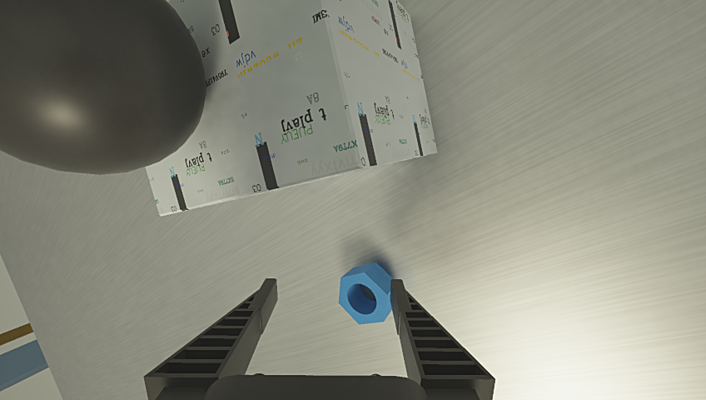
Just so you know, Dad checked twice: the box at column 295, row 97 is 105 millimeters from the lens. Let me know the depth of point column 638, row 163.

The camera is 152 millimeters from point column 638, row 163.

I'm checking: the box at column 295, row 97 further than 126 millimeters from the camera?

No

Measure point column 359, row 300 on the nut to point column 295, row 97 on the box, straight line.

Straight line: 188 millimeters.

